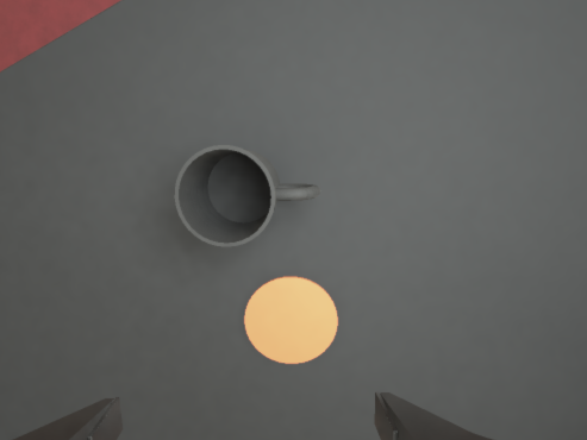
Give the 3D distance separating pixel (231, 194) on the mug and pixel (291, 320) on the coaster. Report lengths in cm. 15 centimeters
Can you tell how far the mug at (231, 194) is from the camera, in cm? 38 centimeters
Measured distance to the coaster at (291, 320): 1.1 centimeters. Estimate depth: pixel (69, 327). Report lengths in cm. 40 centimeters
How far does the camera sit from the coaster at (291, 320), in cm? About 40 centimeters, going by the photo. Is 1.1 centimeters a typo?
